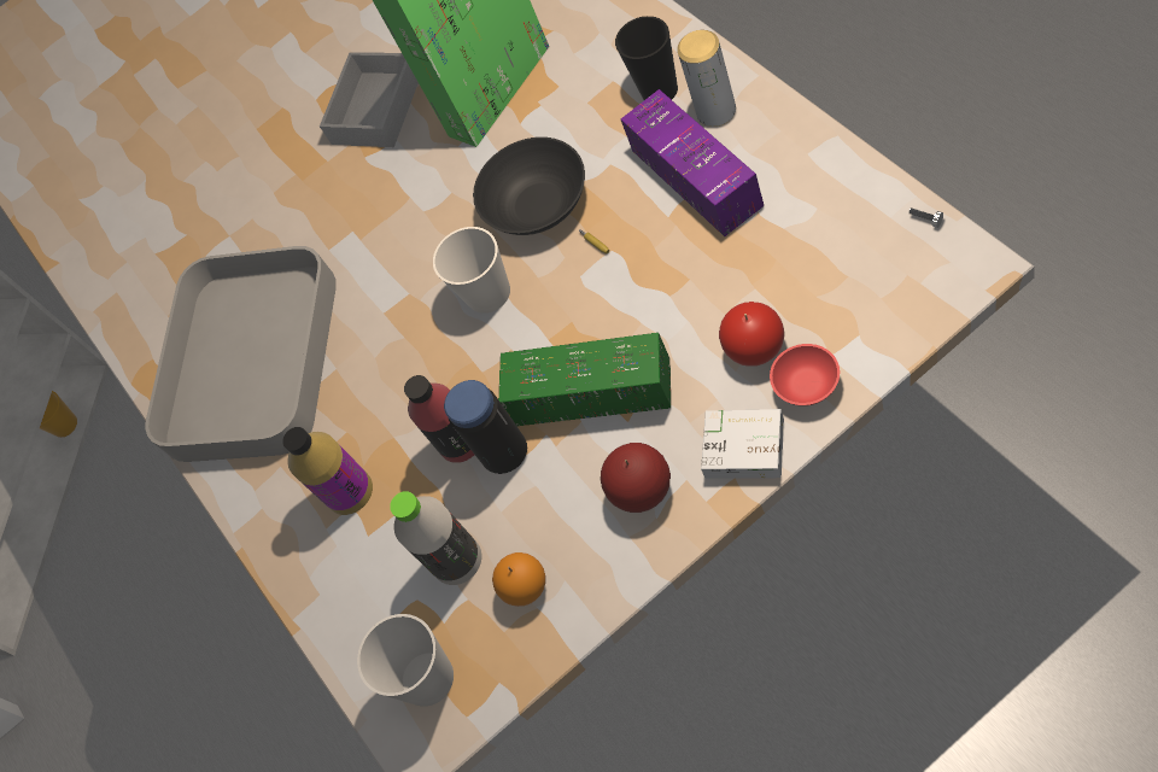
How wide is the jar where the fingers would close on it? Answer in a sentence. I'd estimate 6 centimetres.
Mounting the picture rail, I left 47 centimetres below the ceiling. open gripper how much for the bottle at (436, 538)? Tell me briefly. 6 centimetres wide.
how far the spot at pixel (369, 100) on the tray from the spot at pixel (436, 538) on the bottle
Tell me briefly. Approximately 78 centimetres.
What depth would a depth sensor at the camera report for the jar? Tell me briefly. Approximately 151 centimetres.
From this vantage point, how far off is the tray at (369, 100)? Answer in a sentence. It's 196 centimetres away.
